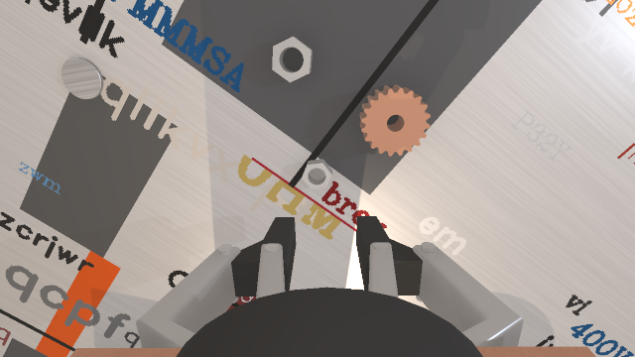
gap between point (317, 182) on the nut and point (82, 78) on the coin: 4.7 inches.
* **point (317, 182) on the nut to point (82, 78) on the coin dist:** 4.7 inches
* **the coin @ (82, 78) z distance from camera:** 6.1 inches
